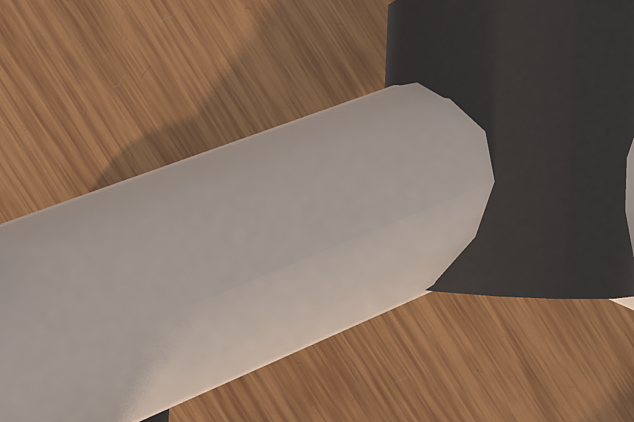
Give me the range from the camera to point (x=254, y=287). 308 millimeters
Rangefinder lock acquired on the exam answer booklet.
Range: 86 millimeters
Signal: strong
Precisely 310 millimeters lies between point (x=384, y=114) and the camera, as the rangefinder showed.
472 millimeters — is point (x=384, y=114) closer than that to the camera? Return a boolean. True
